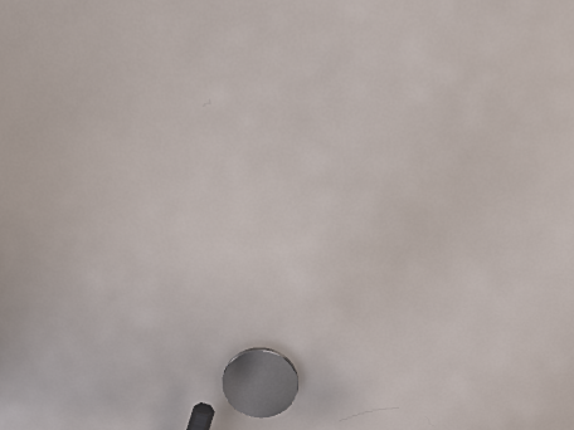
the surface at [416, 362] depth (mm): 192
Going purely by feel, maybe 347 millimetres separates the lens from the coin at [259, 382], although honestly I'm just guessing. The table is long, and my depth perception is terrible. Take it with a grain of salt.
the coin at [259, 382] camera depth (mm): 194
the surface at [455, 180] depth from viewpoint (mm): 178
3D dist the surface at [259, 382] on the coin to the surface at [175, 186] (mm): 63
